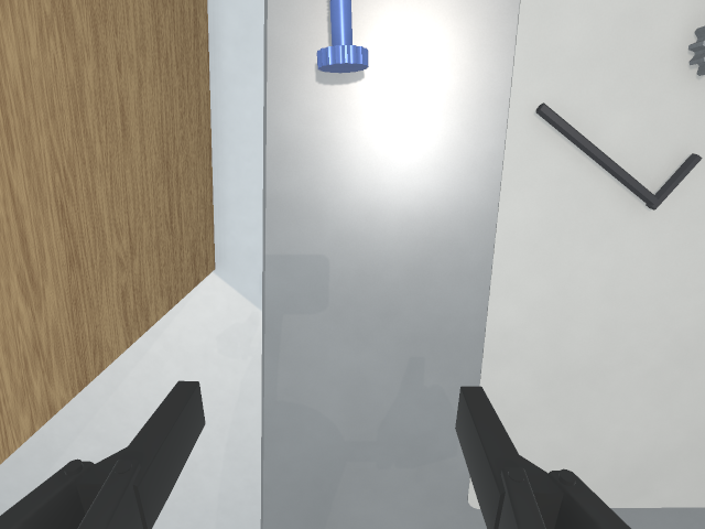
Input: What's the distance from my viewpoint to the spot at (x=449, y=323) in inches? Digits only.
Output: 9.3
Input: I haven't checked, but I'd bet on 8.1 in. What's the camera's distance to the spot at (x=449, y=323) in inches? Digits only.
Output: 9.3
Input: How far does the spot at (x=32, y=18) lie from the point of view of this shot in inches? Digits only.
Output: 17.8
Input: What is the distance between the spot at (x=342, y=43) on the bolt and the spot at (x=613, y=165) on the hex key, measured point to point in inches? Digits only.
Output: 5.9
